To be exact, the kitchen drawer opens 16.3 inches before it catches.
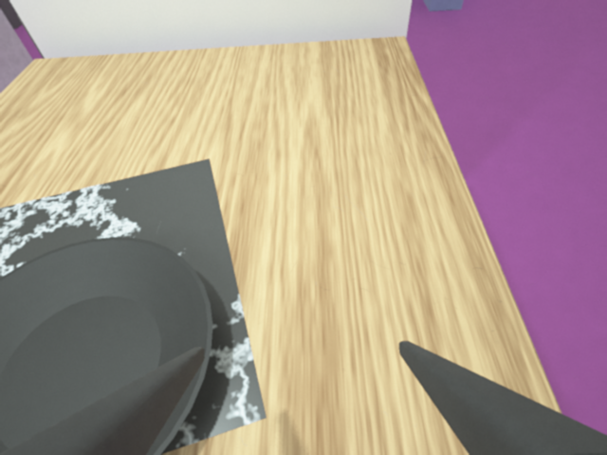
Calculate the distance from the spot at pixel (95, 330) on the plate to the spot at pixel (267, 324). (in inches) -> About 4.8 inches.
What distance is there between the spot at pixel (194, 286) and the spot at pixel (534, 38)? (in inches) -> About 97.2 inches.
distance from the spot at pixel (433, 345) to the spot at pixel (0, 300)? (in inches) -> About 11.9 inches.
